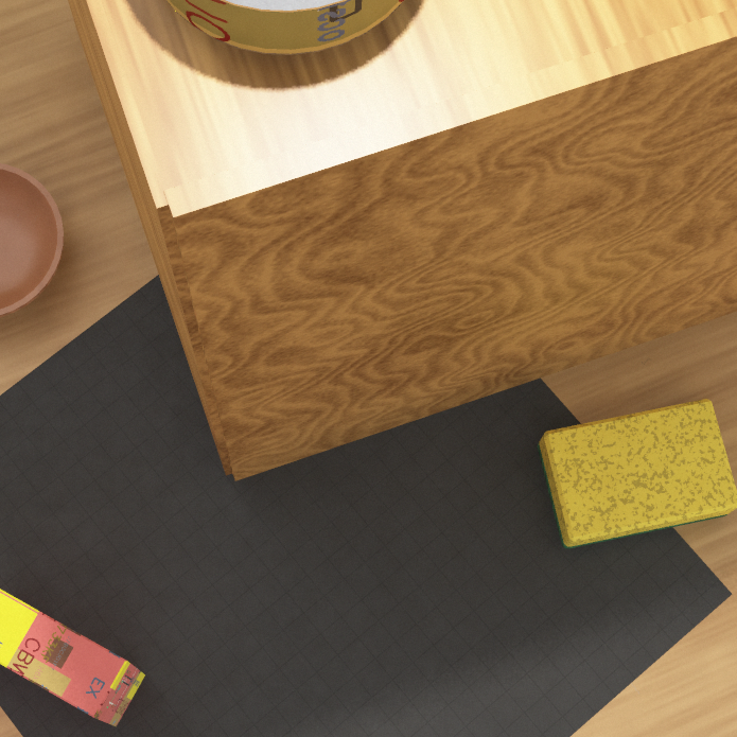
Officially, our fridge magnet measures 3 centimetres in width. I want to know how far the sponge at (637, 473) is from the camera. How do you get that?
Actual size: about 5.8 cm
Edges: (626, 414), (650, 532)
Size in pixels = sqrt((650 - 626)^2 + (532 - 414)^2) = 120 px
Focal length: about 1640 px
Distance = focal length * actual size / size in pixels = 1640 * 5.8 / 120 = 79.3 cm
